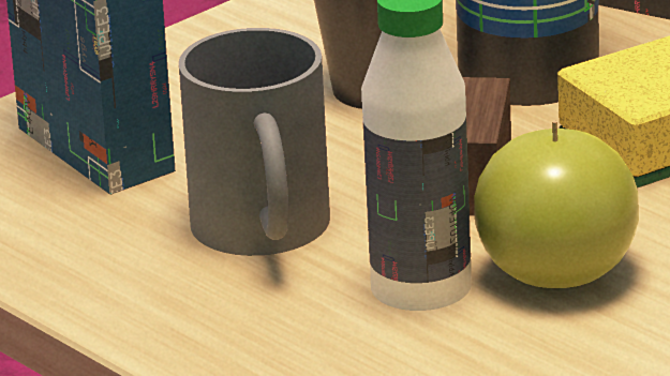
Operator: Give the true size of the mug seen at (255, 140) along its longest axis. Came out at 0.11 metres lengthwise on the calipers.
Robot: 0.11 metres
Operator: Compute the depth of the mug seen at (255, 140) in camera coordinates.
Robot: roughly 1.58 metres
